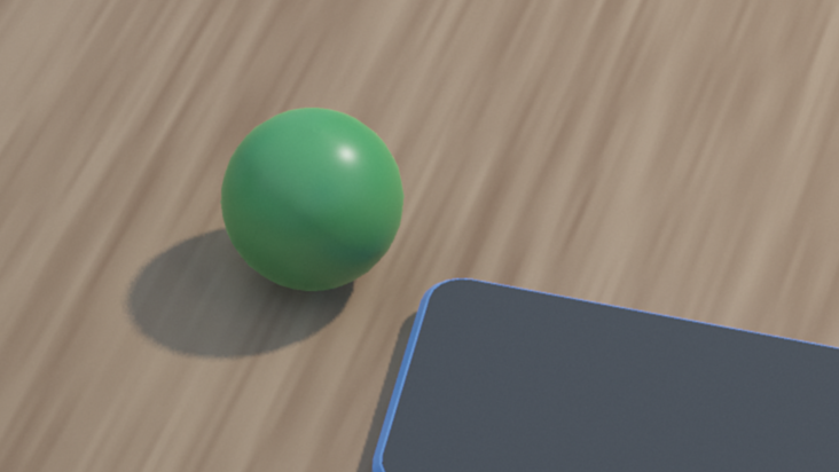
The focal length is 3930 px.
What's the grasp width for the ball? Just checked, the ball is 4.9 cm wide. Measured across, the ball comes to 4.9 cm.
